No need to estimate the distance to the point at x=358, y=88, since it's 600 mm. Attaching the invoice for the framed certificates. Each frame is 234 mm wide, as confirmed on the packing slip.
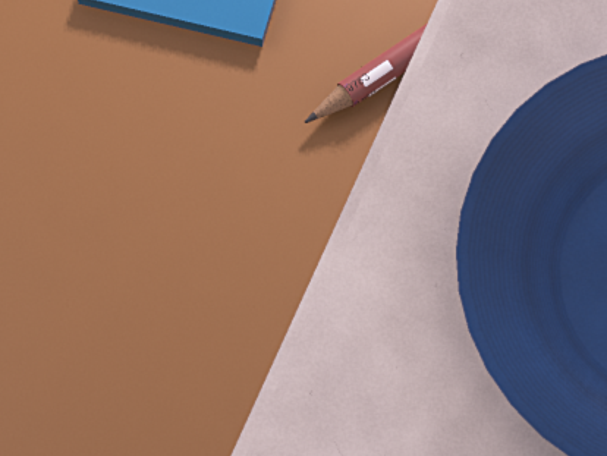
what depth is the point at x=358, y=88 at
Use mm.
The camera is 600 mm from the point at x=358, y=88.

